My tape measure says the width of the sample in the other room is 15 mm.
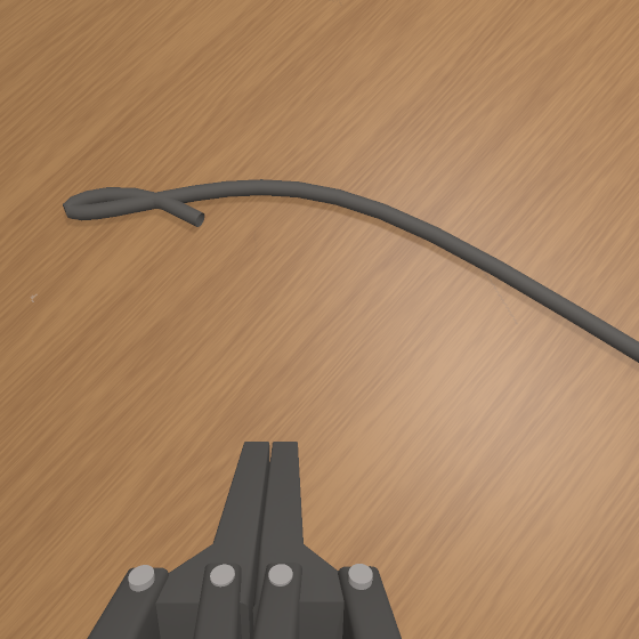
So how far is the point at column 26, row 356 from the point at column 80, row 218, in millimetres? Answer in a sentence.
The direct distance between the point at column 26, row 356 and the point at column 80, row 218 works out to 60 mm.
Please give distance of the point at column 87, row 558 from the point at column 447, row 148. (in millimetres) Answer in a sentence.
Going straight from the point at column 87, row 558 to the point at column 447, row 148 covers 212 mm.
